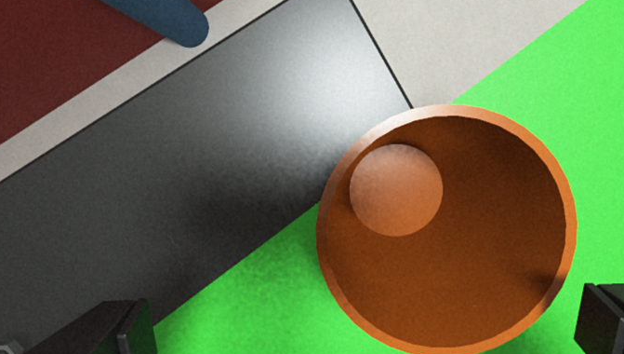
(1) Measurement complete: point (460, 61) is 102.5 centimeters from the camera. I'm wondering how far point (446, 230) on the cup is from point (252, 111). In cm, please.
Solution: It comes to 10.5 centimeters.
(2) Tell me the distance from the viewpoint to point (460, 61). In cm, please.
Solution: It's 102.5 centimeters away.
